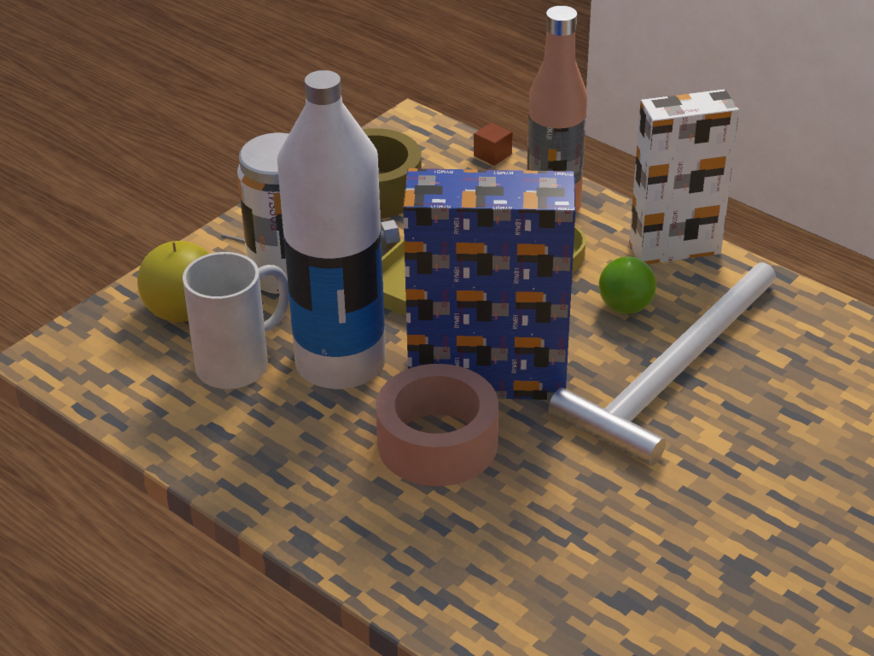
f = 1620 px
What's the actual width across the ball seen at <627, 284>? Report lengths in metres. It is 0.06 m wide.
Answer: 0.06
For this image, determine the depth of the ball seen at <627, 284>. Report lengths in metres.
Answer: 1.7
